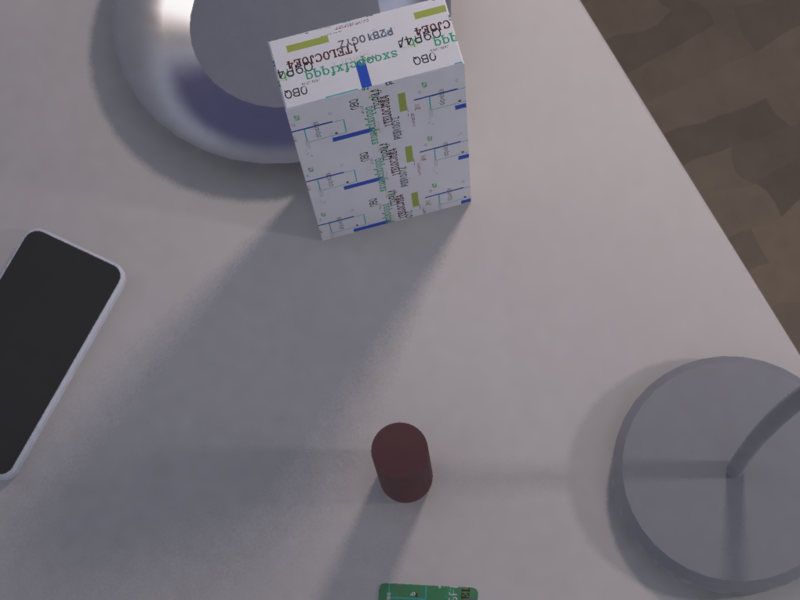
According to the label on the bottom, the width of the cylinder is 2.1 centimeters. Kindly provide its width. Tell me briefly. Edge to edge, the cylinder spans 2.1 centimeters.
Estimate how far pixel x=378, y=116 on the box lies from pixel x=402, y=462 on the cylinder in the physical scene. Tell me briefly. Going straight from pixel x=402, y=462 on the cylinder to pixel x=378, y=116 on the box covers 13.4 centimeters.
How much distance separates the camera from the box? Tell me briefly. The box sits 64.2 centimeters from the camera.
